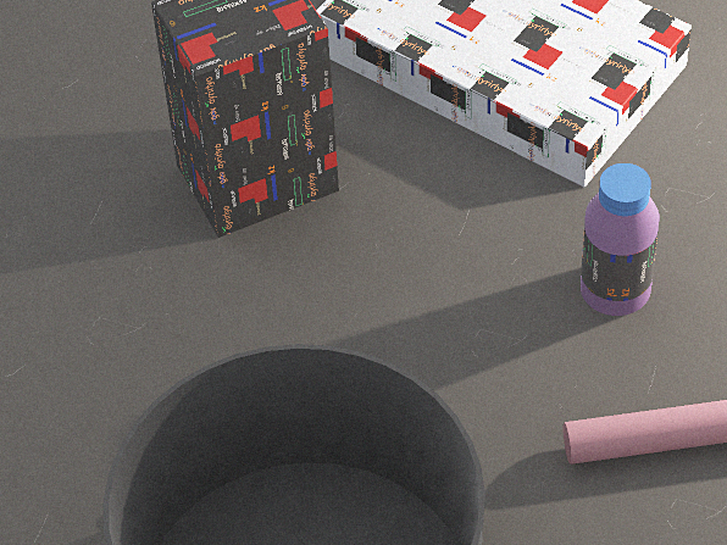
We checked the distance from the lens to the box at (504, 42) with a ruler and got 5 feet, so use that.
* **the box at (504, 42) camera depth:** 5 feet
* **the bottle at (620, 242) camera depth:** 4 feet
